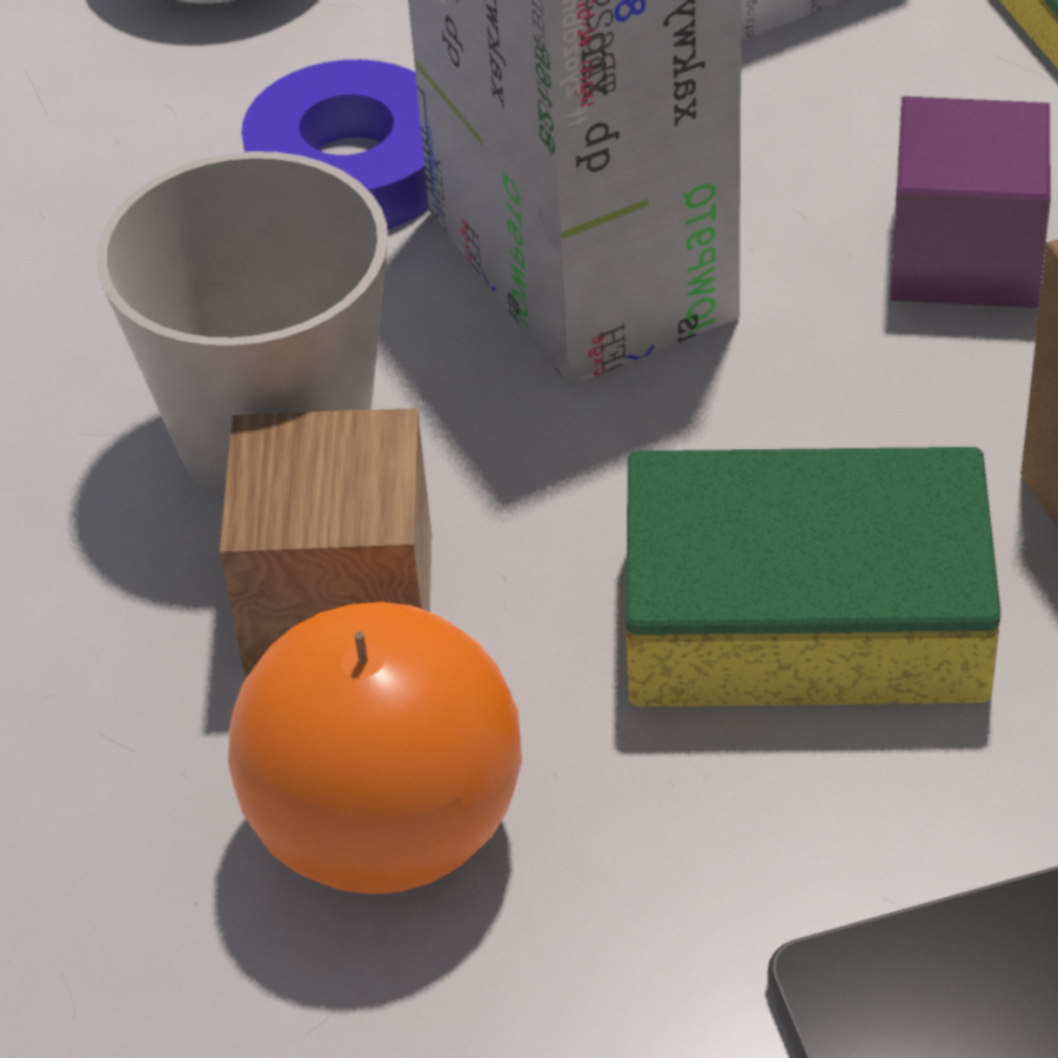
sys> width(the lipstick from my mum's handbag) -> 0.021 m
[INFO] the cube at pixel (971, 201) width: 0.05 m
